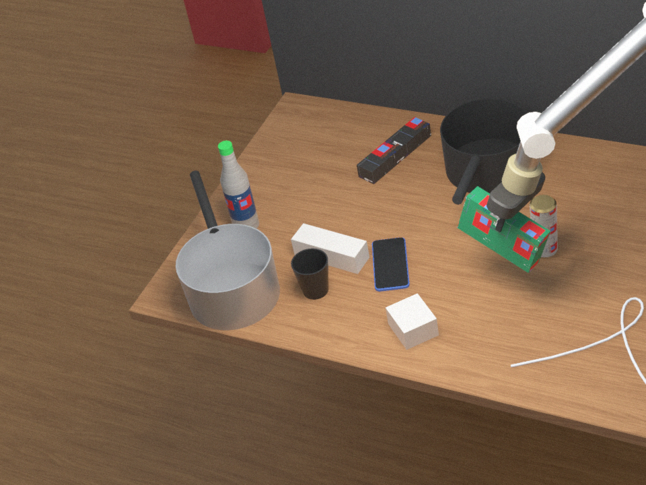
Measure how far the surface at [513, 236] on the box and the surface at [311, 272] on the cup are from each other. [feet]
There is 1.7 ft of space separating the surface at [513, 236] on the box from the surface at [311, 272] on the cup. 1.7 ft
